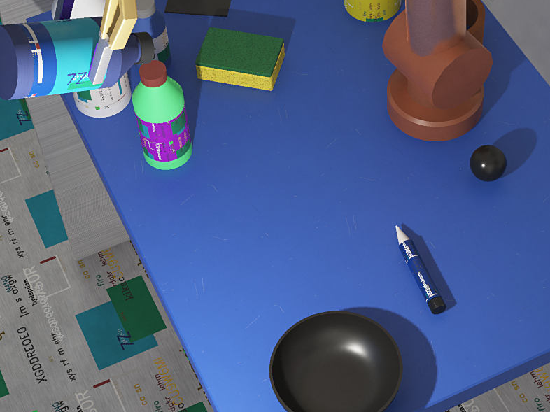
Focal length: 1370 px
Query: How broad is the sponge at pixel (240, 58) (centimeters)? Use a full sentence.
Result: The true width of the sponge at pixel (240, 58) is 7 centimetres.
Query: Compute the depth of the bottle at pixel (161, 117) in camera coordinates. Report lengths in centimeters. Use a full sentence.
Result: The bottle at pixel (161, 117) has a depth from the camera of 155 centimetres.
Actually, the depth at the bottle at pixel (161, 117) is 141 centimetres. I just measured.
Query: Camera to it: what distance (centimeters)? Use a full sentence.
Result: The depth of the bottle at pixel (161, 117) is 141 centimetres.
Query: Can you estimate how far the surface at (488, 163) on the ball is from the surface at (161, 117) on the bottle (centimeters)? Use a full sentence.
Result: Measured point to point, the surface at (161, 117) on the bottle and the surface at (488, 163) on the ball are 34 centimetres apart.
